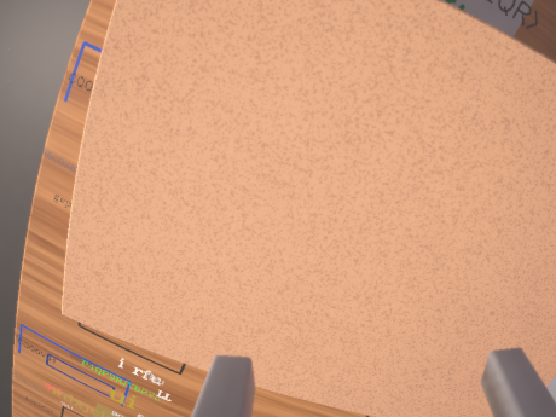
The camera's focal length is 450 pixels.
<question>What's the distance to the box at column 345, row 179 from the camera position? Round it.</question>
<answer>14 centimeters.</answer>
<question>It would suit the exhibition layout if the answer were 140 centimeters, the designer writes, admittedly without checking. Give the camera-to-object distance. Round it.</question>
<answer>14 centimeters.</answer>
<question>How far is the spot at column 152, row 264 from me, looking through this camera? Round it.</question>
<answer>16 centimeters.</answer>
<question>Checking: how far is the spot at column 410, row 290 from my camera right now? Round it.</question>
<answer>16 centimeters.</answer>
